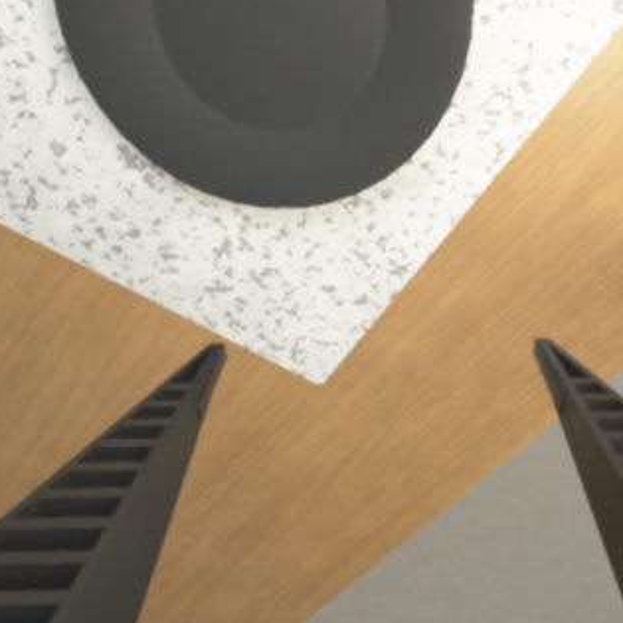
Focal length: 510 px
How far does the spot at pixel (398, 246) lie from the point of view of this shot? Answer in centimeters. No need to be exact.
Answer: 41 centimetres
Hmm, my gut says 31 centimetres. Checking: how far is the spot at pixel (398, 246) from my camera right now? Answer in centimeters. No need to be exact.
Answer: 41 centimetres
